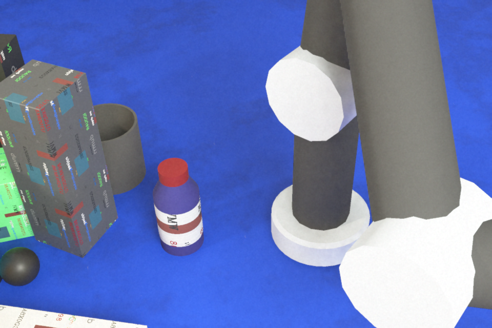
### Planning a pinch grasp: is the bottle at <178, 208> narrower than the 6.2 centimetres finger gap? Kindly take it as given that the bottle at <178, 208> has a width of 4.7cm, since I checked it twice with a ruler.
Yep

